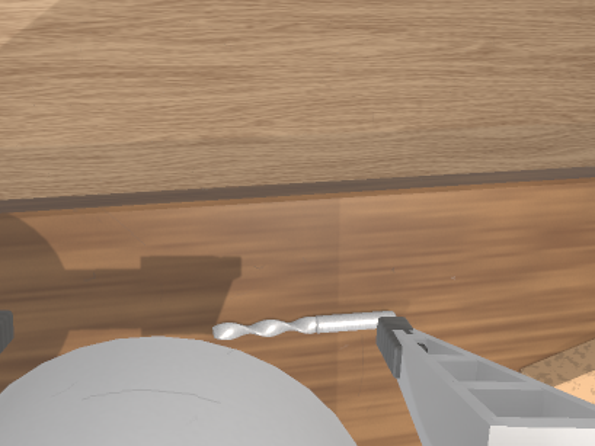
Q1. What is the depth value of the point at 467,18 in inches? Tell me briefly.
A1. I'd estimate 47.7 in.

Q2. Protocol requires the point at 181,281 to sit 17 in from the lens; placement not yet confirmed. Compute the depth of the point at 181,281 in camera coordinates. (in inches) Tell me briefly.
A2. I'd say 9.4 in.

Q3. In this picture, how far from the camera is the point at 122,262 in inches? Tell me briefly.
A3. Around 9 in.

